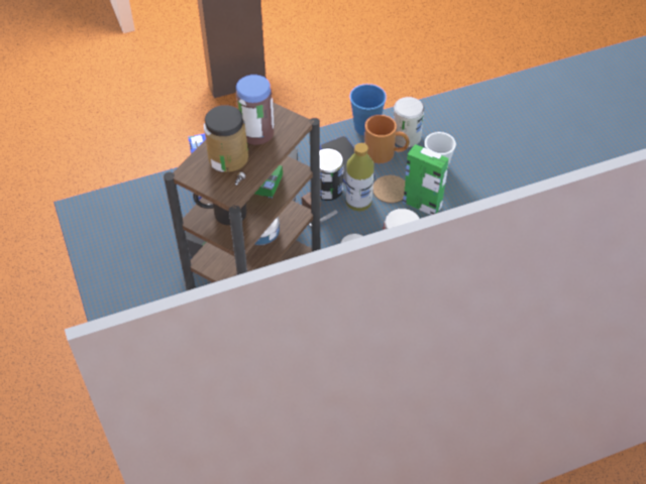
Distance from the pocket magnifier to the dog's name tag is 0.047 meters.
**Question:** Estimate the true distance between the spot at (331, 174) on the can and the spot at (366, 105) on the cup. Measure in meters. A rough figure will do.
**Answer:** approx. 0.3 meters

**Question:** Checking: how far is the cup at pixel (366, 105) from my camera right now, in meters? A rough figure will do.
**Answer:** approx. 2.4 meters

